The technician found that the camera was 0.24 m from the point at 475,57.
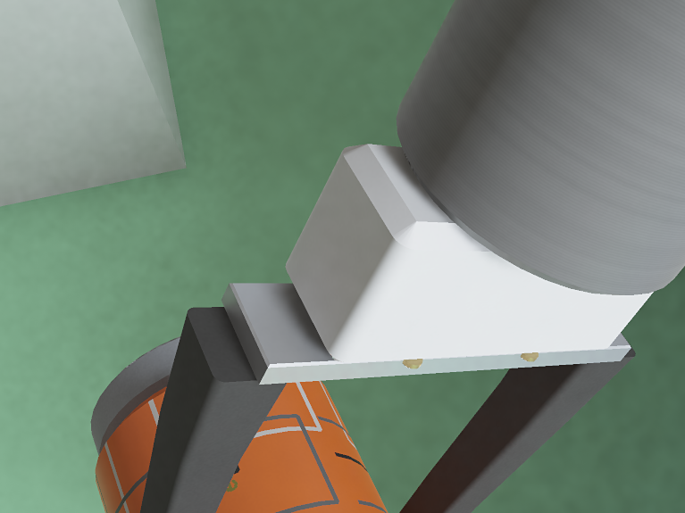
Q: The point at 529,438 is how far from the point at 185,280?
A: 1.683 m.
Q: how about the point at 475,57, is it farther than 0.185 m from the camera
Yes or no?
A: Yes.
